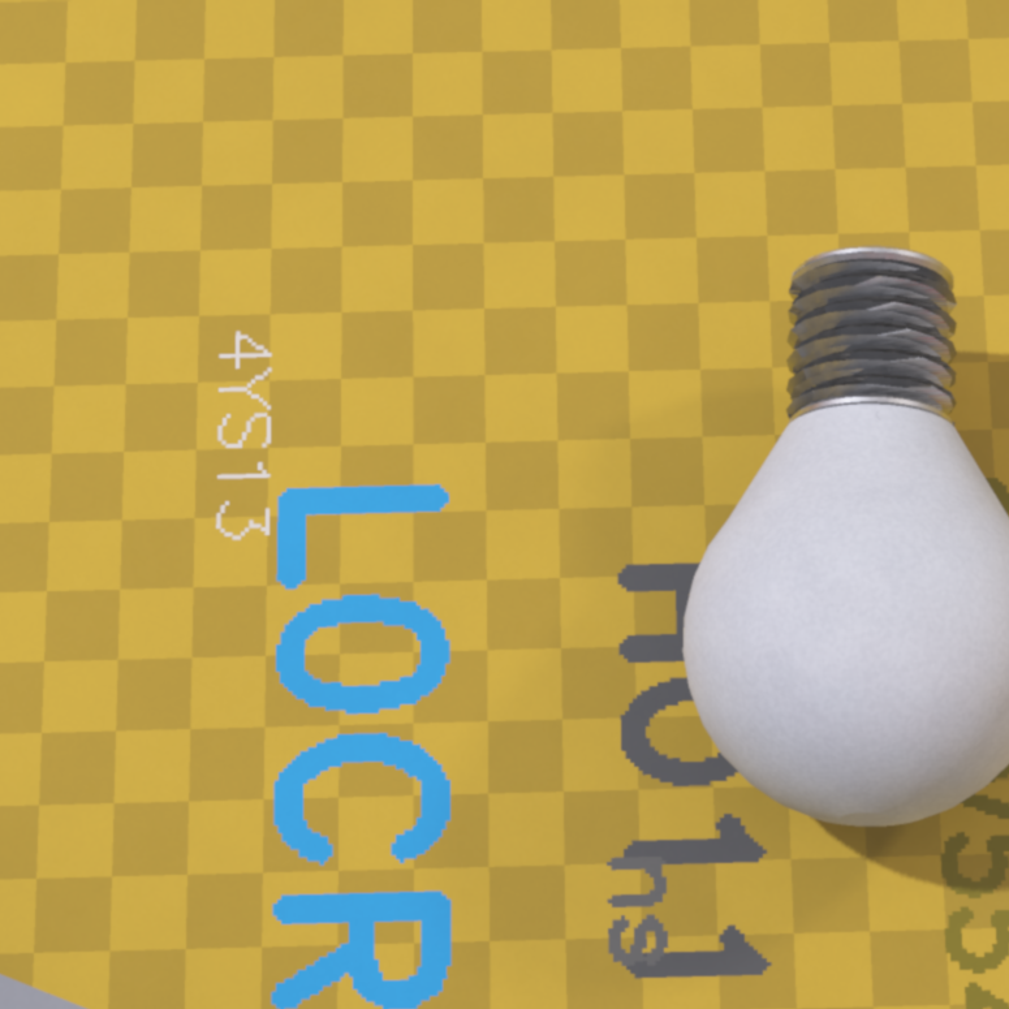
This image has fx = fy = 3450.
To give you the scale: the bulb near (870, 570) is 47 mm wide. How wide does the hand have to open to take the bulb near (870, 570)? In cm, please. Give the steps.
True size = 4.7 cm (from the question)
Answer: 4.7 cm
